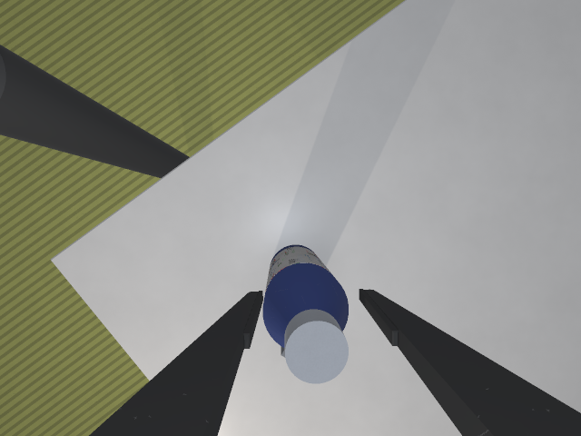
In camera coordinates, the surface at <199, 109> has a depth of 97 cm.
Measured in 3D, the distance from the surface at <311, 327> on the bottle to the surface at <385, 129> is 23.2 cm.
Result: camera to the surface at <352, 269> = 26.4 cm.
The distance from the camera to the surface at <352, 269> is 26.4 cm.
